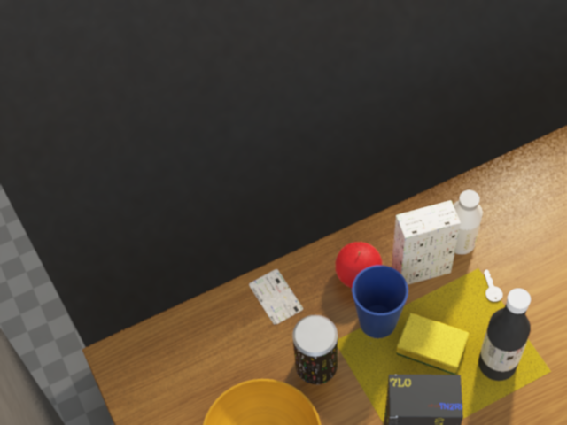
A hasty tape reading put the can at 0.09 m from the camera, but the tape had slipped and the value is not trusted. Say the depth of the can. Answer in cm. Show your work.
Real span ≈ 6.3 cm
Endpoints: (294, 350), (337, 350)
Span in pixels = 337 - 294 = 43 px
Focal length ≈ 1070 px
Distance from the camera = focal length × real span / span in pixels = 1070 × 6.3 / 43 = 156.8 cm
